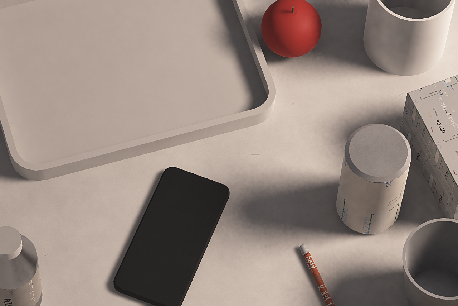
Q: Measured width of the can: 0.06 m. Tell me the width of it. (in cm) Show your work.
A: Physical span = 6.0 cm, as given
No estimate is needed, so the answer is 6.0 cm.
